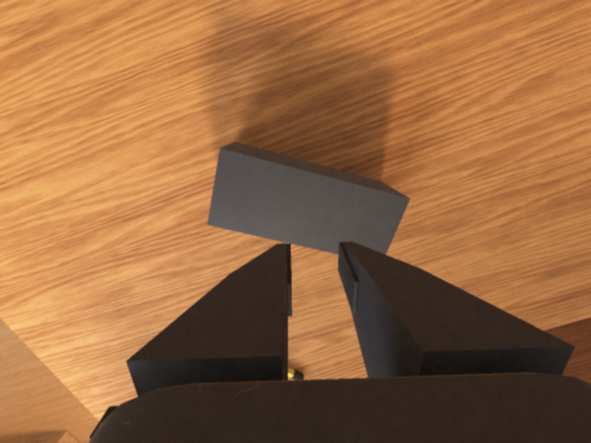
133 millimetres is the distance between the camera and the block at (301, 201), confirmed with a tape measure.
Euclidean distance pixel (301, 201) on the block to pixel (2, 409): 2010 millimetres
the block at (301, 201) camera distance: 133 millimetres
